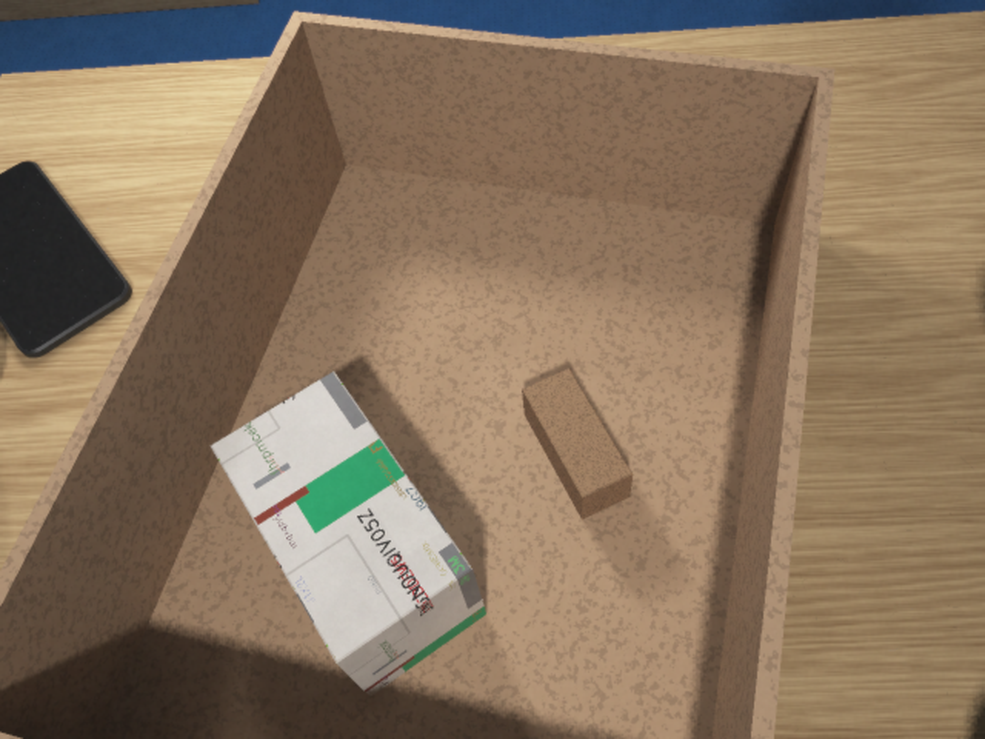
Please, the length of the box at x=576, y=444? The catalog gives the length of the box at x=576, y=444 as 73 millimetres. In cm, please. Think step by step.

Actual size = 7.3 cm (your figure)
No estimate is needed, so the answer is 7.3 cm.
